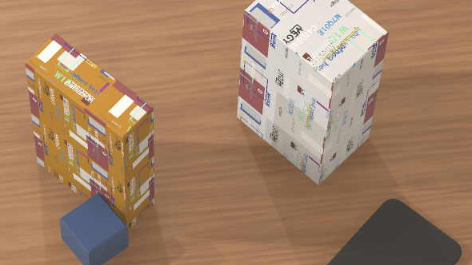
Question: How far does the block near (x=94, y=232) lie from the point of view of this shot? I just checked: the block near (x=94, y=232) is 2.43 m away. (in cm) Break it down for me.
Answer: Depth: about 243.0 cm (given)
Answer: 243.0 cm
